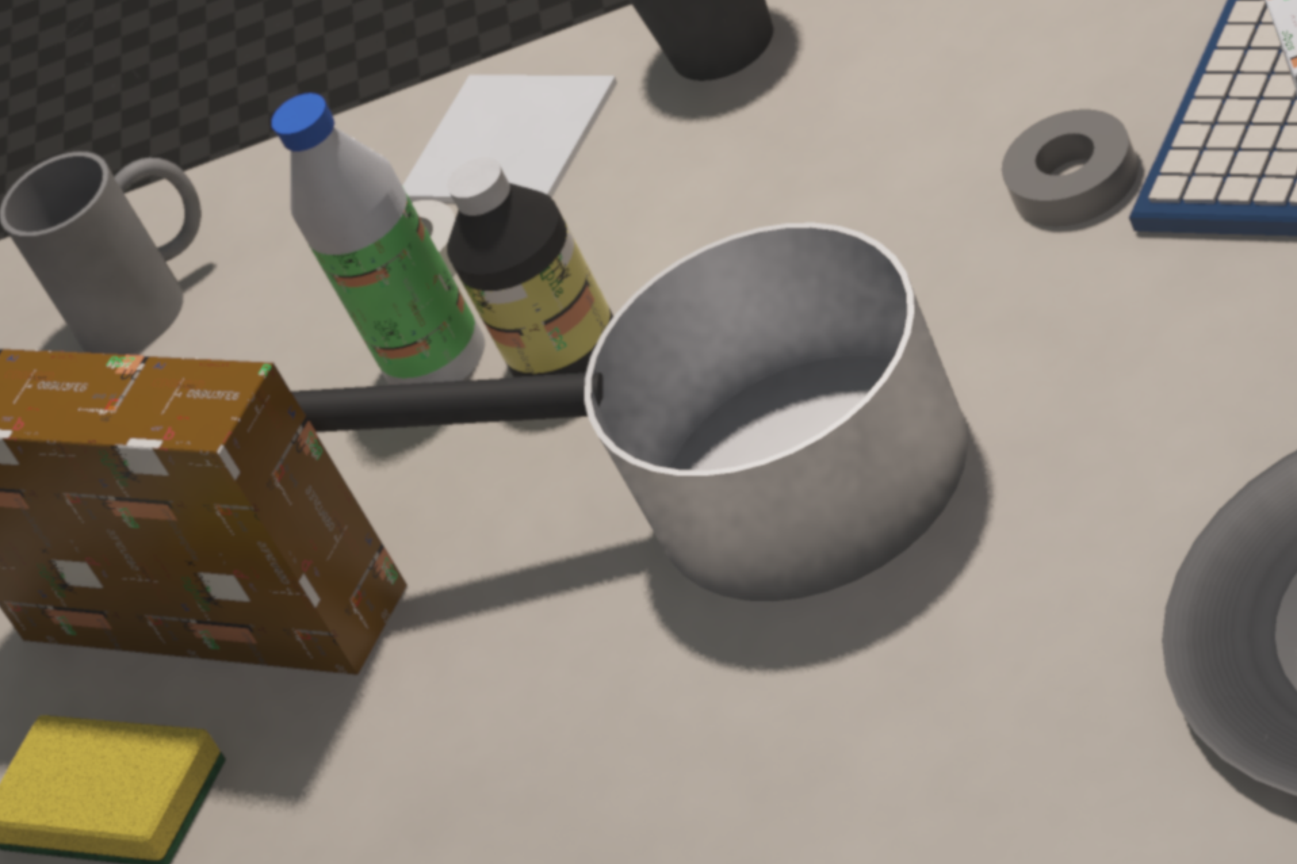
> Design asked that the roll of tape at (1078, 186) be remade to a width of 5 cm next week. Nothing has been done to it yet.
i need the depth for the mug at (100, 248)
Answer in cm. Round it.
approx. 216 cm
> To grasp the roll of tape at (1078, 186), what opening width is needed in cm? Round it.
approx. 7 cm
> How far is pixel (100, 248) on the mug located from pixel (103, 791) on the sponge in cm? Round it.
approx. 37 cm
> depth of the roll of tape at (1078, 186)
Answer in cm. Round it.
approx. 197 cm
